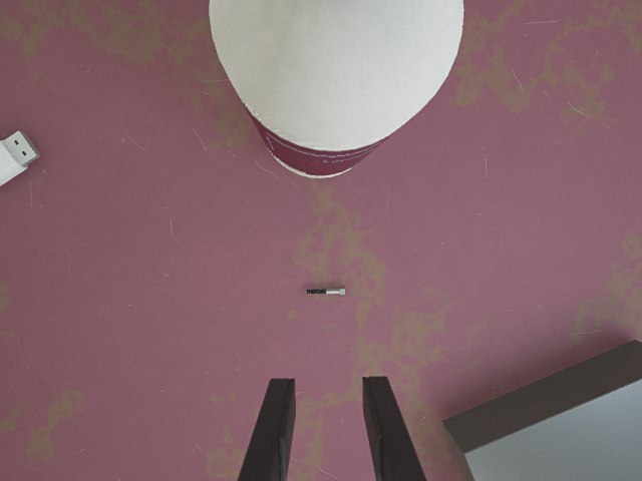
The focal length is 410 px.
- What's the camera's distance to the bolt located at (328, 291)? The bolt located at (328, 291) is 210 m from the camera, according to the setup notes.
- That 210 m doesn't fit this picture. I'd estimate 214 millimeters.
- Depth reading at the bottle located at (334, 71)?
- 80 millimeters
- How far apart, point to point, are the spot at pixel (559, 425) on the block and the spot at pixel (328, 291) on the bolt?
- 126 millimeters
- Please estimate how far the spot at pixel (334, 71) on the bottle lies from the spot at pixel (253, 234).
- 142 millimeters
